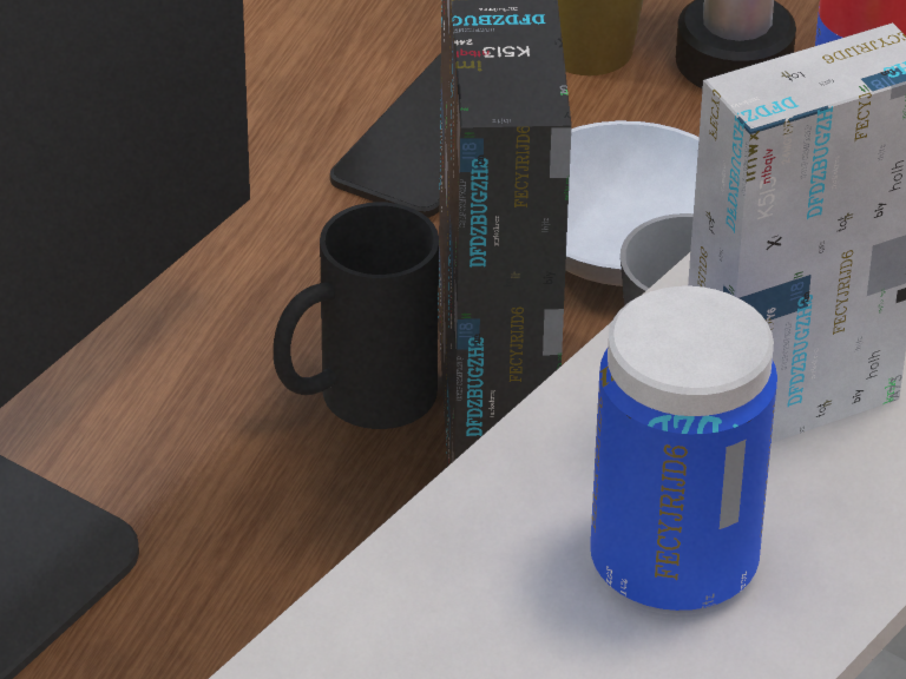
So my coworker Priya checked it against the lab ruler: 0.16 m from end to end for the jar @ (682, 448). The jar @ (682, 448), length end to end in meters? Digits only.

0.16

